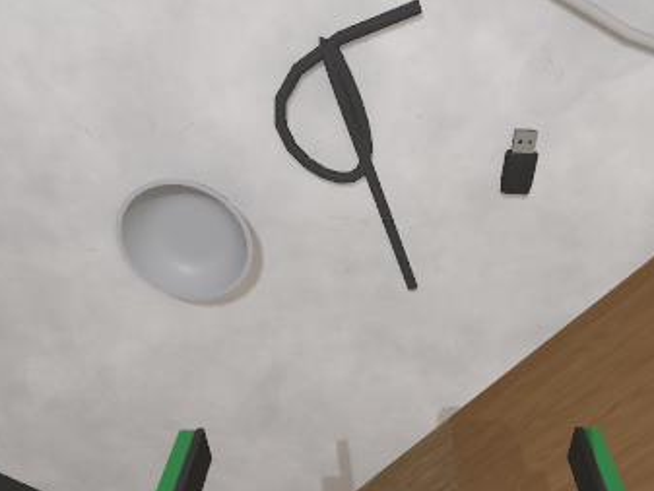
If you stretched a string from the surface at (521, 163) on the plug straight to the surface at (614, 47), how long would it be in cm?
Around 7.1 cm
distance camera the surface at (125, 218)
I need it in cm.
Around 33 cm
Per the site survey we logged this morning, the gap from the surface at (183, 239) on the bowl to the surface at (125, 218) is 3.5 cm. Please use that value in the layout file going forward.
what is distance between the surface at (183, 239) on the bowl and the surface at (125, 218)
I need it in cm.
3.5 cm
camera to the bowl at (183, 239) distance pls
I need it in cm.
Around 34.8 cm
